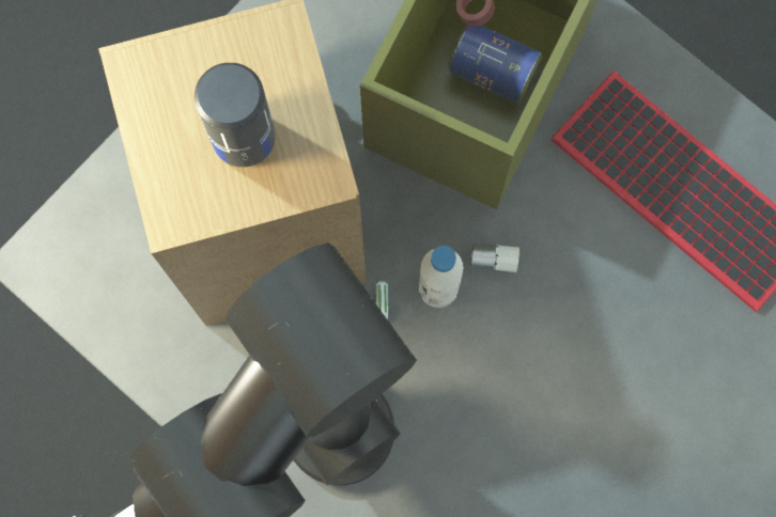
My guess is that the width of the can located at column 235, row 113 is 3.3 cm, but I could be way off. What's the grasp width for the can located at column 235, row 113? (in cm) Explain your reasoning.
Distance from the camera ≈ 116.3 cm
Edges: (204, 125), (267, 104)
Span in the image = √((267 − 204)² + (125 − 104)²) = 66 px
Focal length ≈ 1240 px
Physical span = distance from the camera × span in the image / focal length = 116.3 × 66 / 1240 = 6.2 cm
